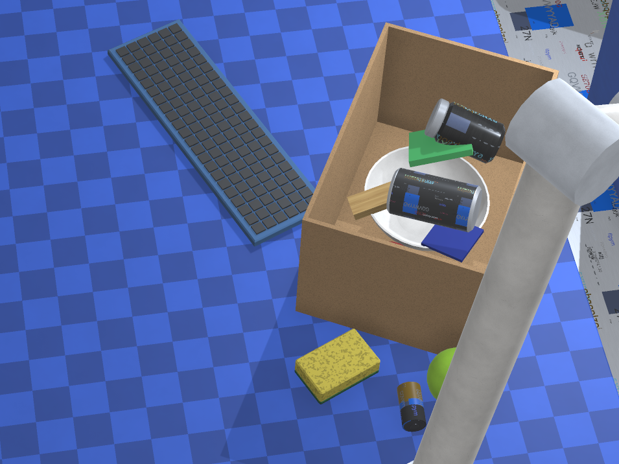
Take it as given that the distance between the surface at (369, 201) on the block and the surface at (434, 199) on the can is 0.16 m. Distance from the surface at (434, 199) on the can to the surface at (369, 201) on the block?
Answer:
0.16 m
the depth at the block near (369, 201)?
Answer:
3.58 m
